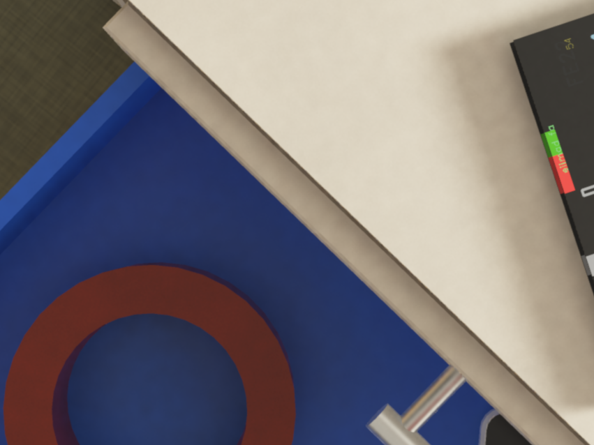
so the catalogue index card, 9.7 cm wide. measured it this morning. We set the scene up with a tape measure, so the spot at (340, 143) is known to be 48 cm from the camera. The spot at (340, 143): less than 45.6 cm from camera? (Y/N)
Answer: N
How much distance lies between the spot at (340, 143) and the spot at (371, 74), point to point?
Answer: 2.1 cm
